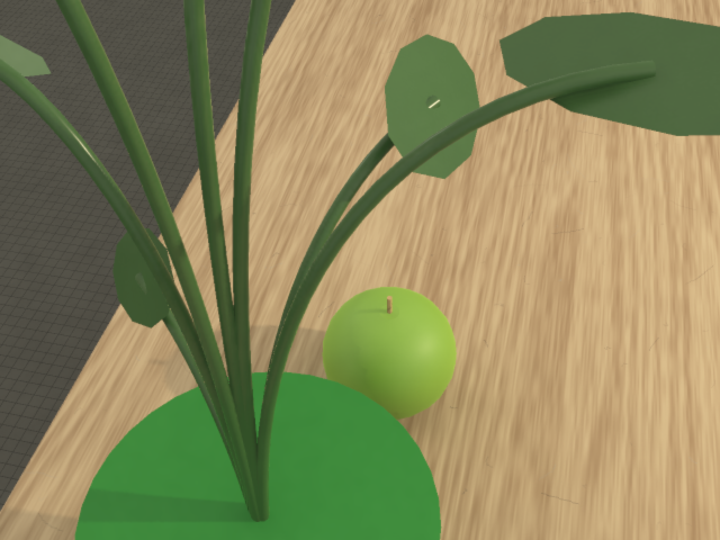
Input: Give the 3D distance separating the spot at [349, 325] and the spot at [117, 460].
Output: 5.7 in.
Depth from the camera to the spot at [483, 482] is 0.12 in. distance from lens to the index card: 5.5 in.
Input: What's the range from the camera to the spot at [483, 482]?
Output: I think there's been a mix-up: it looks like 16.7 in, not 0.12 in.
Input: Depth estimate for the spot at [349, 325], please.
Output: 16.5 in.
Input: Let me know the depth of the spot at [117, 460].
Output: 12.1 in.
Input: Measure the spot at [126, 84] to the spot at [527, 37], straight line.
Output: 79.7 in.
